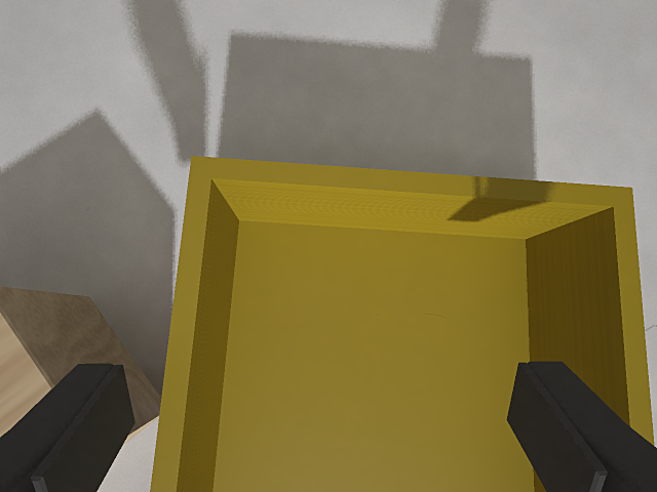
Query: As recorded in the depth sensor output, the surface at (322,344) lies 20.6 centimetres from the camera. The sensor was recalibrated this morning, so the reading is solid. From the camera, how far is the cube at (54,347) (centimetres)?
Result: 15 centimetres
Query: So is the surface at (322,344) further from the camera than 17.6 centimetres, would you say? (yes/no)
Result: Yes
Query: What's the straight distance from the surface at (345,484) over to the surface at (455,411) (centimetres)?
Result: 6.4 centimetres
